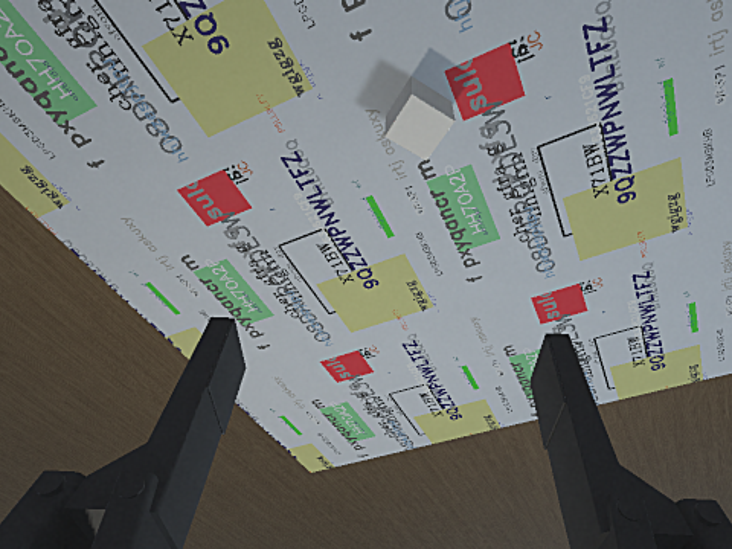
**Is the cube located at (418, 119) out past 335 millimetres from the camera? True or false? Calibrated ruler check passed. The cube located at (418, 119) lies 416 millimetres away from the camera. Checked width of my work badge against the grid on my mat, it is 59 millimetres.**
True

